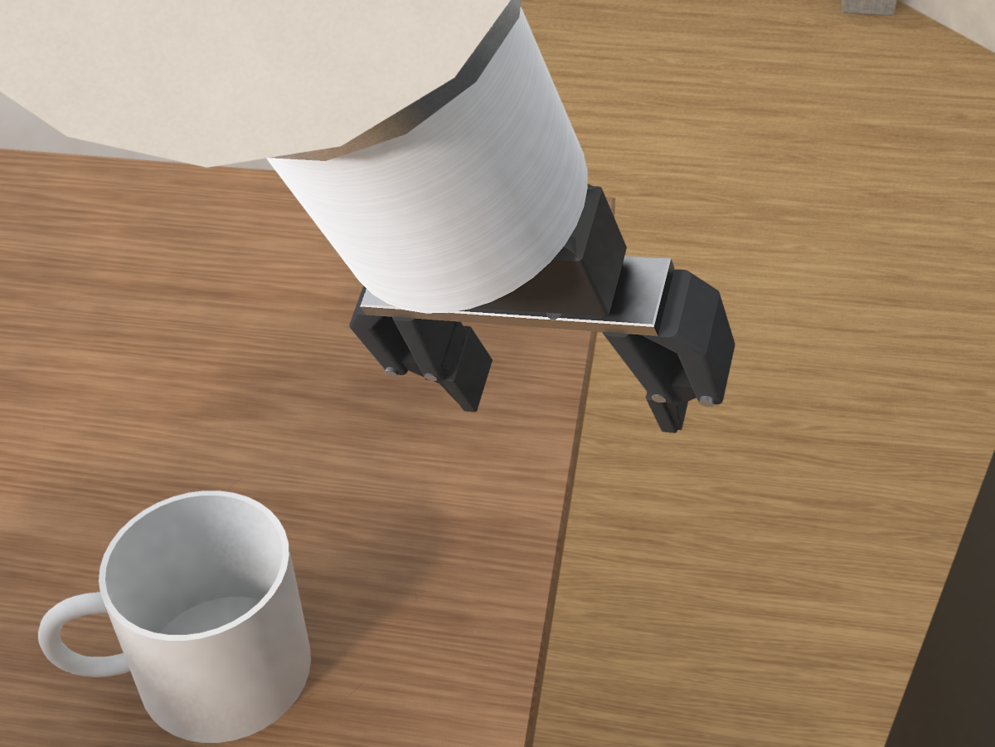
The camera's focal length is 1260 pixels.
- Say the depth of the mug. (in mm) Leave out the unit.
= 674
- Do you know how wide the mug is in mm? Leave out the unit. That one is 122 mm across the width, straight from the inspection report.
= 122
